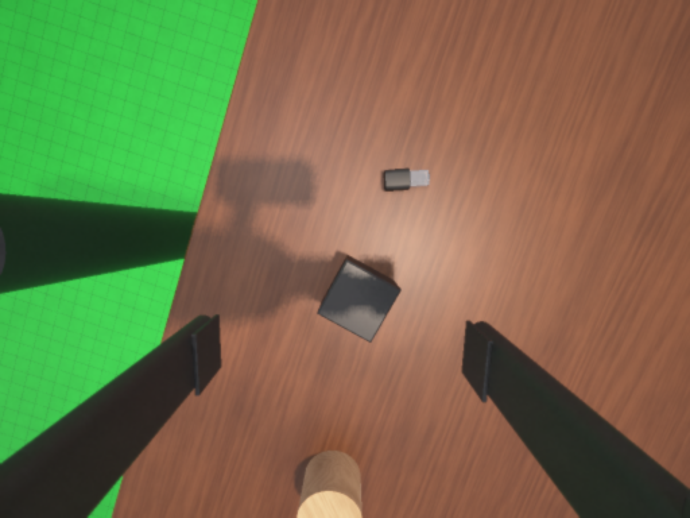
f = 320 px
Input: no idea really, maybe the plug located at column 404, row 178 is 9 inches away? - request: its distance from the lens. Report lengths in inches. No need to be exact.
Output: ~10 inches
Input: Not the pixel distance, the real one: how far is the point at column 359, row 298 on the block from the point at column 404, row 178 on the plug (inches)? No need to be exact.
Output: ~4 inches
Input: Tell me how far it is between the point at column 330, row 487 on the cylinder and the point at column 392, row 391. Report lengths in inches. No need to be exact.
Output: ~3 inches
